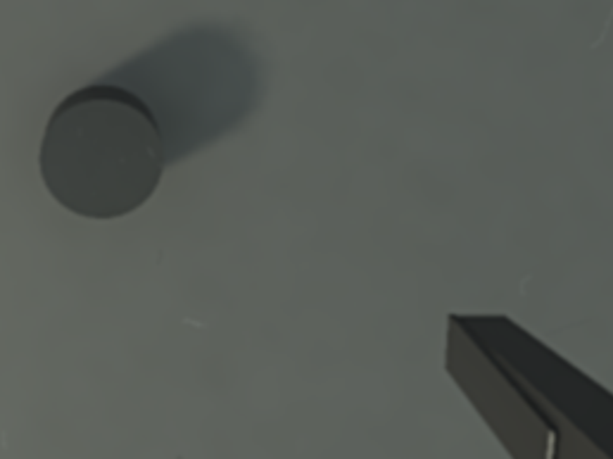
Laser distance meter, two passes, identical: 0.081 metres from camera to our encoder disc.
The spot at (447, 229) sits 0.263 metres from the camera.
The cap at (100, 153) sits 0.204 metres from the camera.
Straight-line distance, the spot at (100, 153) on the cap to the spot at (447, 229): 0.117 metres.
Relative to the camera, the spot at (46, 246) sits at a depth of 0.231 metres.
